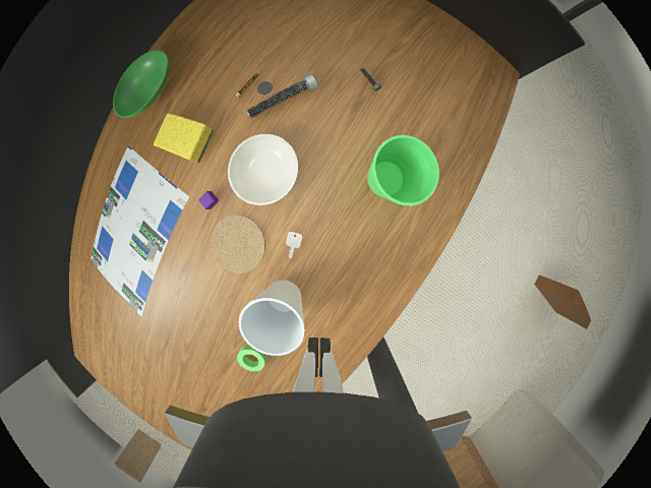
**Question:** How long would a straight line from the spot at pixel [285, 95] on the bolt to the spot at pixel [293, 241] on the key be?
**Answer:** I'd say 229 millimeters.

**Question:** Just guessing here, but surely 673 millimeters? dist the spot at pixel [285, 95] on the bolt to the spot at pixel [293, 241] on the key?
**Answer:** About 229 millimeters, straight-line.

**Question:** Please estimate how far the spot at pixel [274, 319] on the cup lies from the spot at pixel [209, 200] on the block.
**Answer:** Just about 210 millimeters.

